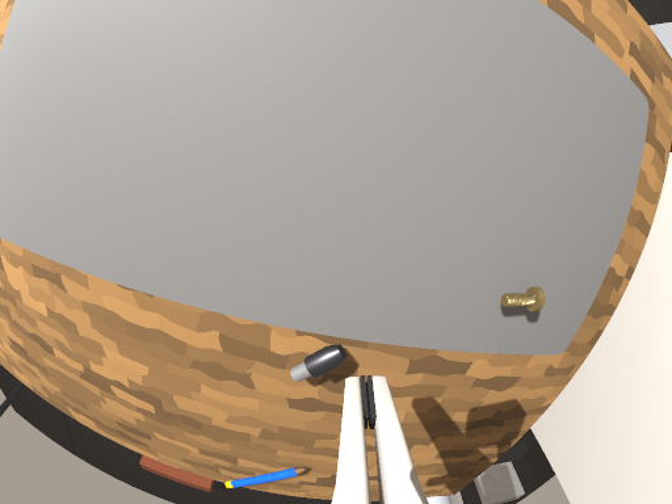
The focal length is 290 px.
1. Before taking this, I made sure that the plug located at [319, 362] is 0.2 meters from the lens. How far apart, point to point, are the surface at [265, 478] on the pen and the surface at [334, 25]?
~0.474 meters
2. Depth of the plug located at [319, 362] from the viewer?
0.2 meters
